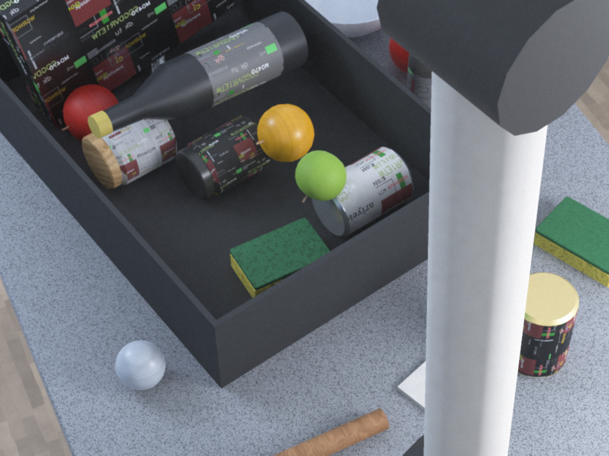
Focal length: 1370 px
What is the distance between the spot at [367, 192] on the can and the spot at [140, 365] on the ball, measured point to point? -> 35 cm
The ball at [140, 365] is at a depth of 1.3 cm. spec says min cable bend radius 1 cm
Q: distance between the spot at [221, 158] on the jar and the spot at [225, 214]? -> 8 cm
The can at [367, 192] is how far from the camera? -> 166 cm
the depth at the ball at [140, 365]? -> 1.3 cm can't be right. It looks like about 153 cm.
